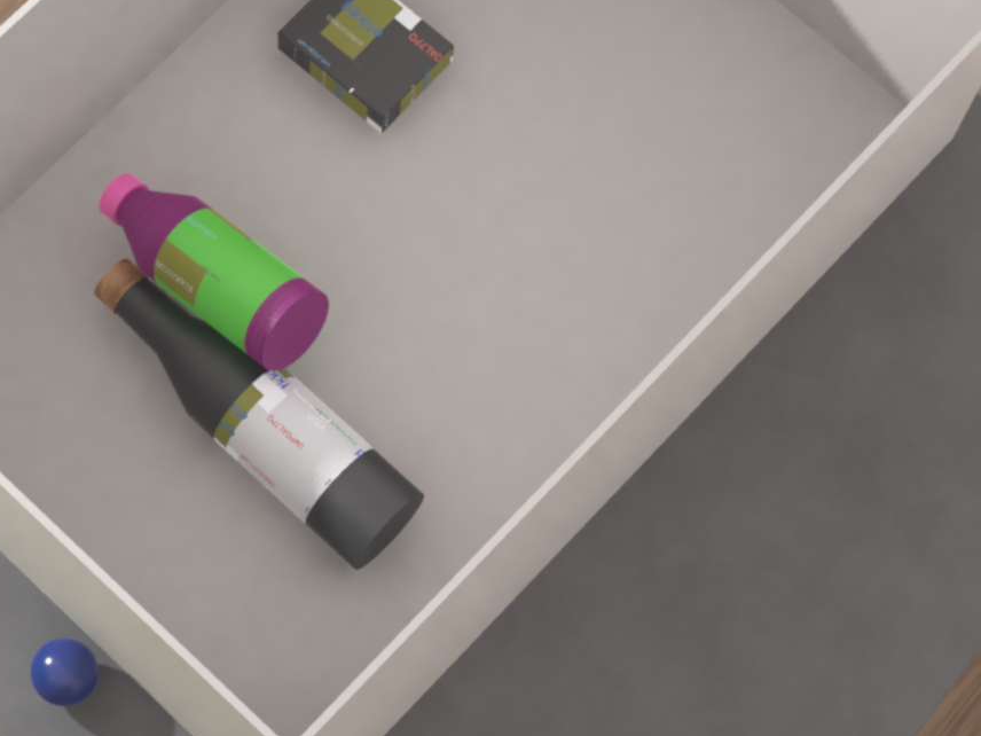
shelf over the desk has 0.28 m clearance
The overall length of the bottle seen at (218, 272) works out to 0.16 m.
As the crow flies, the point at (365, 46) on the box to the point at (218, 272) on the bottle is 0.21 m.
